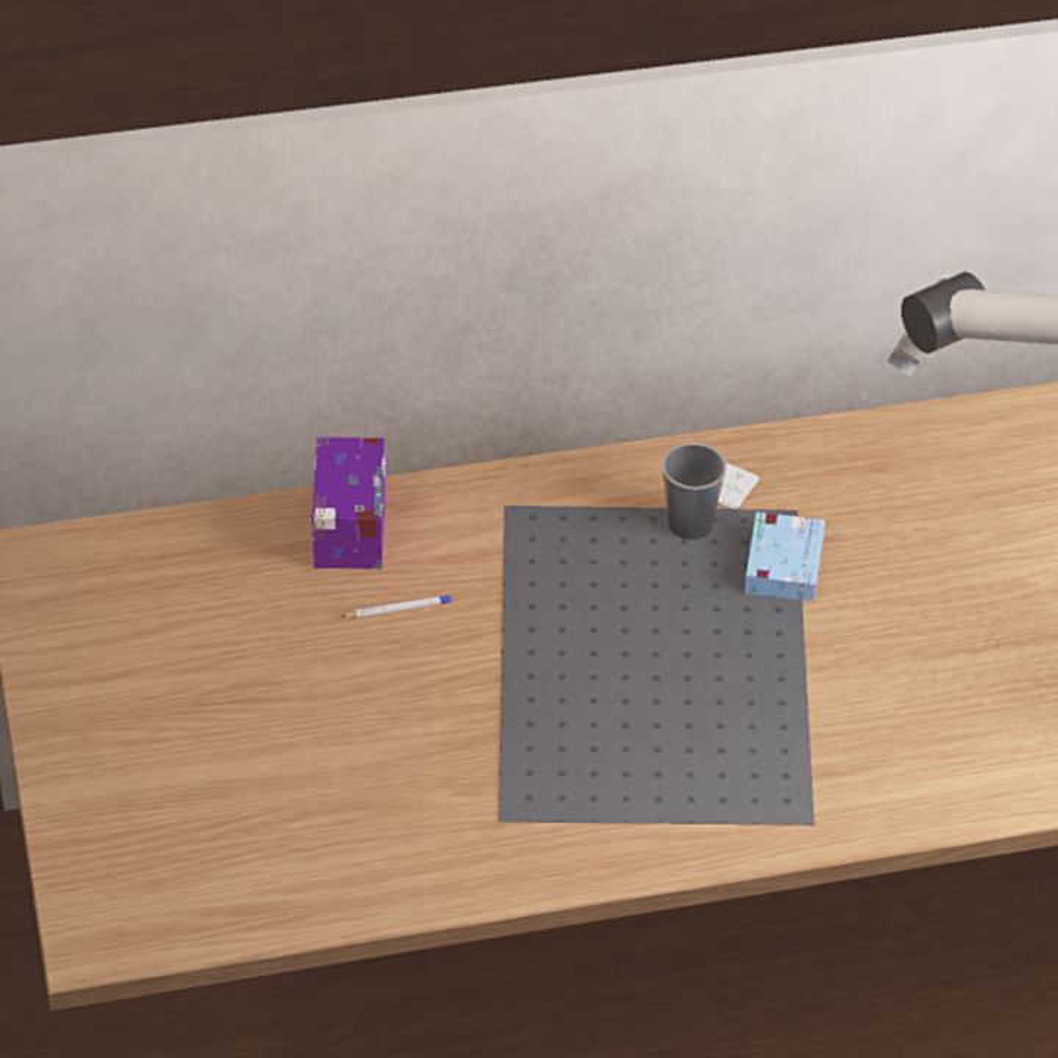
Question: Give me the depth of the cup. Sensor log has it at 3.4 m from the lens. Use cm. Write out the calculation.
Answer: Depth = 340.0 cm (given)
No estimate is needed, so the answer is 340.0 cm.
